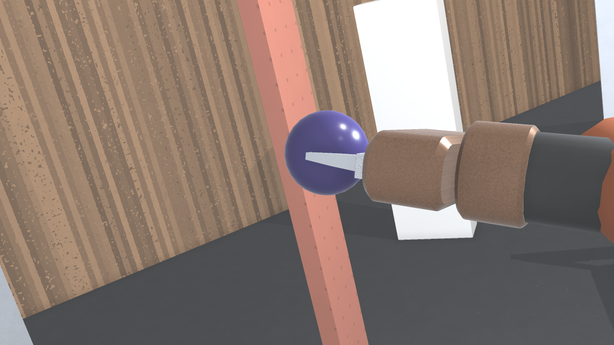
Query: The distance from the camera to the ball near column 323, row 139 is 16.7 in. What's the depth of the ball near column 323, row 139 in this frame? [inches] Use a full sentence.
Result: Seen from the camera, the ball near column 323, row 139 lies at a depth of 16.7 in.
